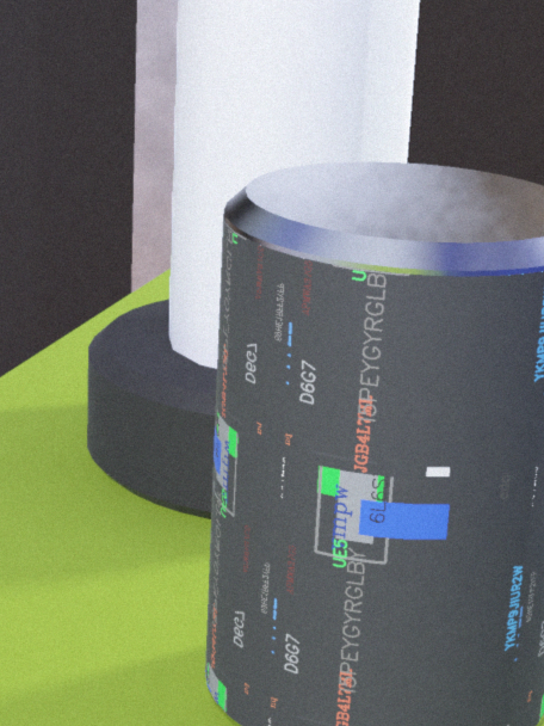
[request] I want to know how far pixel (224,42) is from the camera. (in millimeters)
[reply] 441 mm
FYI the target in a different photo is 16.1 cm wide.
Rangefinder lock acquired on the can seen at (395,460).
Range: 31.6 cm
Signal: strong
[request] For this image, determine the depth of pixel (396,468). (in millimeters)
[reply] 316 mm
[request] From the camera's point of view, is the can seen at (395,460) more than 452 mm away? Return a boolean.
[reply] false
